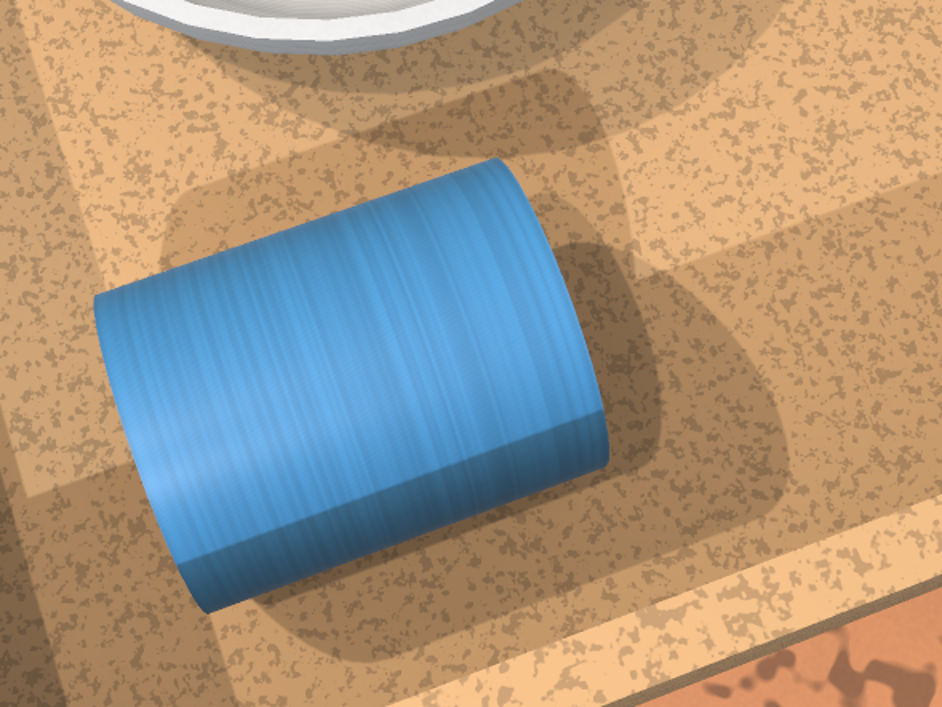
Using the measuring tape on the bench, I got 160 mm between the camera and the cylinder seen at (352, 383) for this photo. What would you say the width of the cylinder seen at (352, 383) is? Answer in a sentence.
The true width of the cylinder seen at (352, 383) is 47 mm.
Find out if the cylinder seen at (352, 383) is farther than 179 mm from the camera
Nope.
